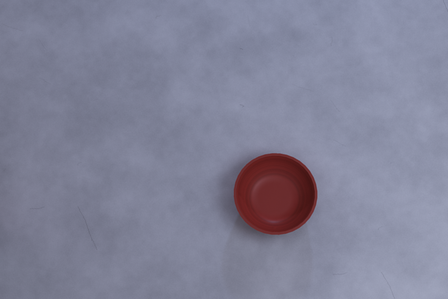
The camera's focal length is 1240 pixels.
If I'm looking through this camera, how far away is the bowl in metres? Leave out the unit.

1.42

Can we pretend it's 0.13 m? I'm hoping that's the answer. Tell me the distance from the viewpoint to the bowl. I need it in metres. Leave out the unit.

1.42

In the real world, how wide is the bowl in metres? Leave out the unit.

0.09

